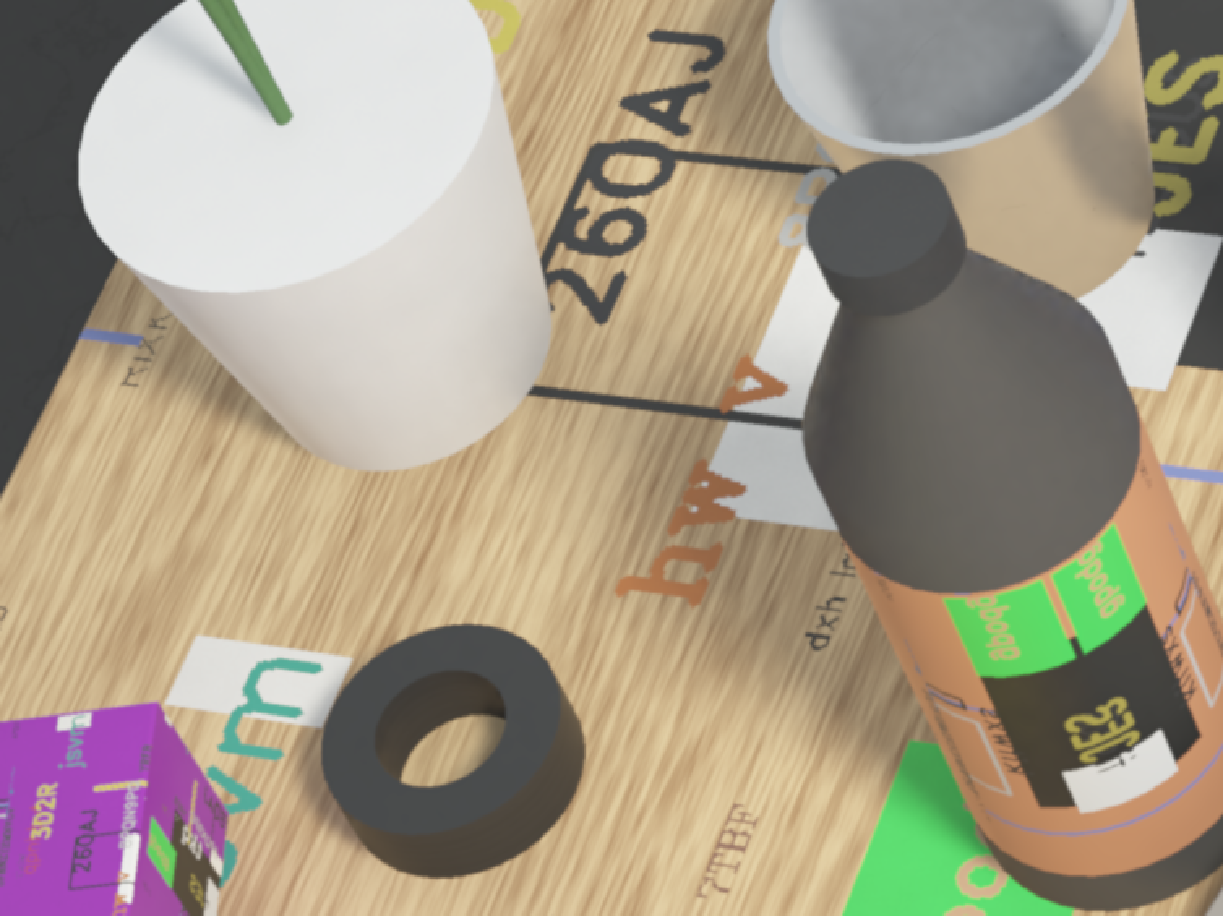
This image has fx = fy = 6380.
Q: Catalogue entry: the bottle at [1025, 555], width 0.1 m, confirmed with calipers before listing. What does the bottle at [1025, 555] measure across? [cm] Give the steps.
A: Physical span = 10.0 cm, as given
There's nothing to calculate: the width is 10.0 cm.
